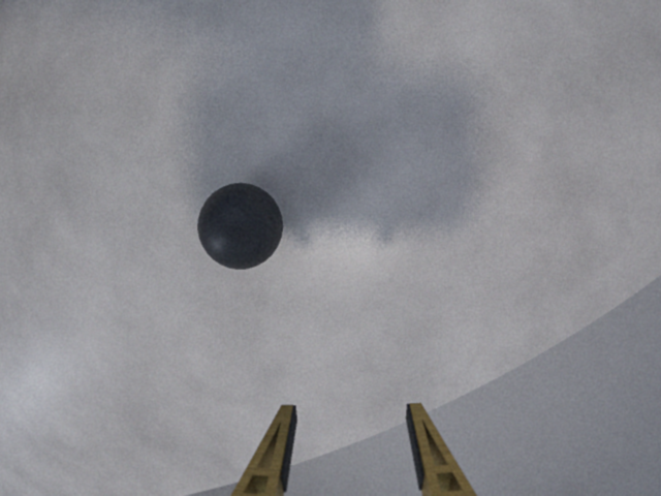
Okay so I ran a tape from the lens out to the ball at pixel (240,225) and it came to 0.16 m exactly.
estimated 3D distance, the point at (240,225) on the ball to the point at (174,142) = 0.07 m
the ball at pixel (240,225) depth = 0.16 m
